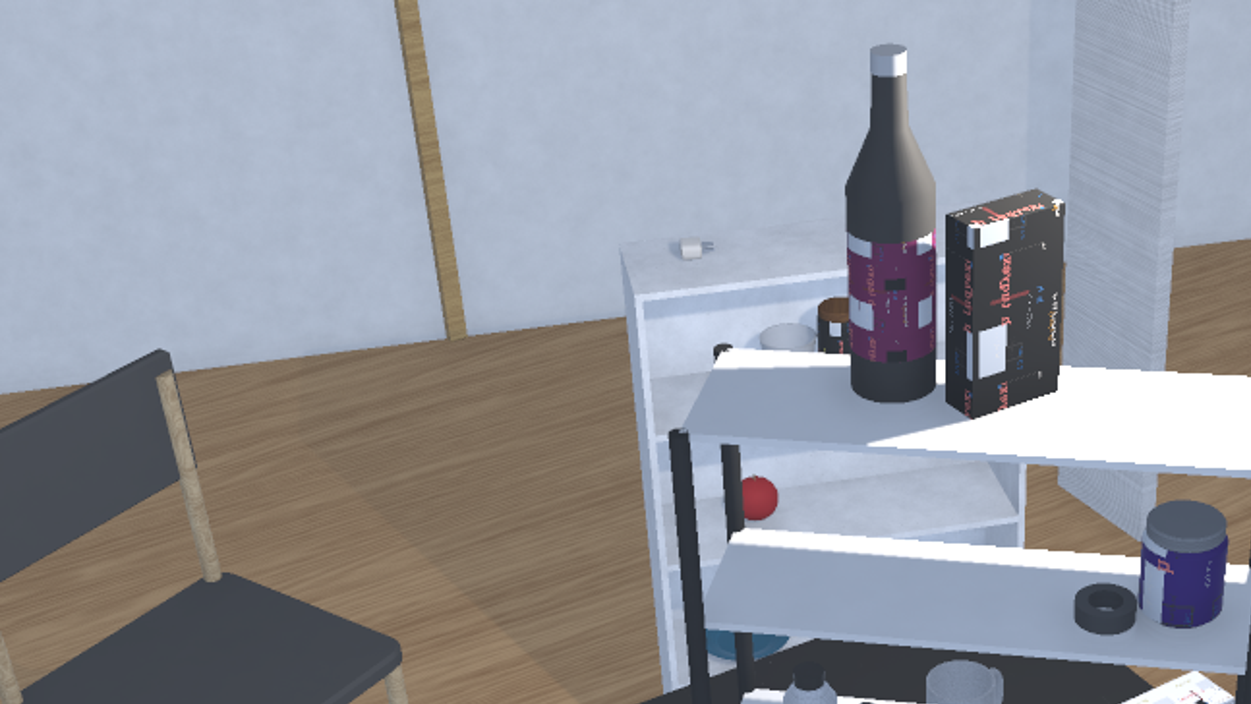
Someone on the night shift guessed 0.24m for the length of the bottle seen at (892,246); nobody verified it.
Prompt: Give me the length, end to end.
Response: 0.31m

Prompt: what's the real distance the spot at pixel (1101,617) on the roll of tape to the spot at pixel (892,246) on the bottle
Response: 0.38m

